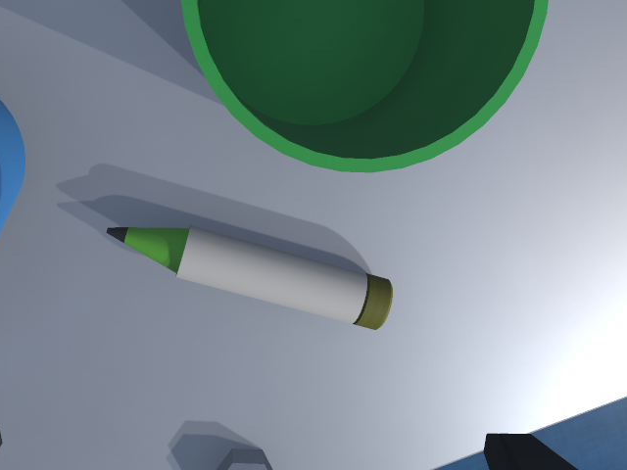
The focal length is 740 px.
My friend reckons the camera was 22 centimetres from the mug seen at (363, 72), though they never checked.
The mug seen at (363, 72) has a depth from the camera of 24 centimetres.
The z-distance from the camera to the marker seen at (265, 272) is 23 centimetres.
